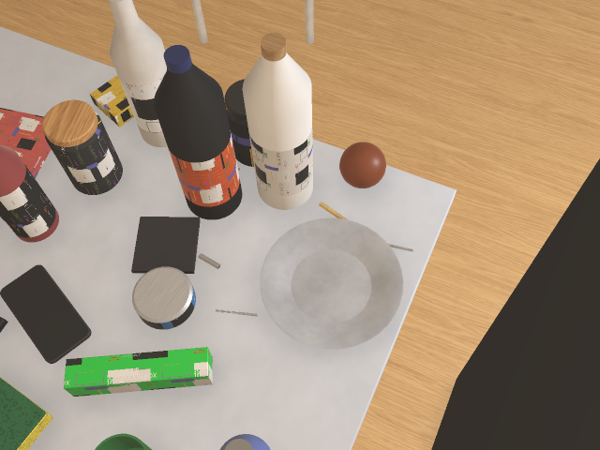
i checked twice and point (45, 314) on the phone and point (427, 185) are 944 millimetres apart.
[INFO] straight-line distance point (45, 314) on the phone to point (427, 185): 944 millimetres
